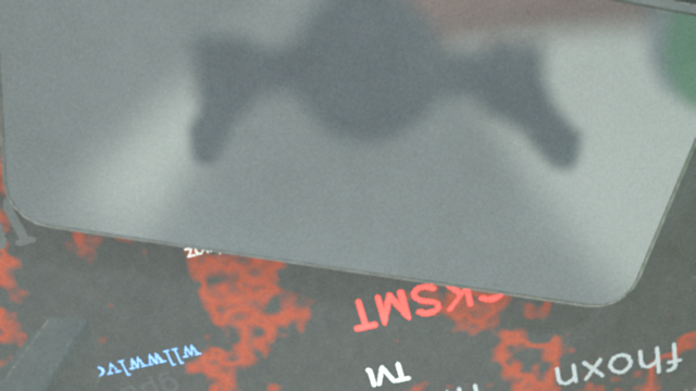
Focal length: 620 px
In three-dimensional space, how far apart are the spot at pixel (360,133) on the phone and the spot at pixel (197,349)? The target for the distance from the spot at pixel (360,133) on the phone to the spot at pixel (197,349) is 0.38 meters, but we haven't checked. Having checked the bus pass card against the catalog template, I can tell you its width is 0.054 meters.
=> 0.08 meters
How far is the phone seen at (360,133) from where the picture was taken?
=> 0.139 meters
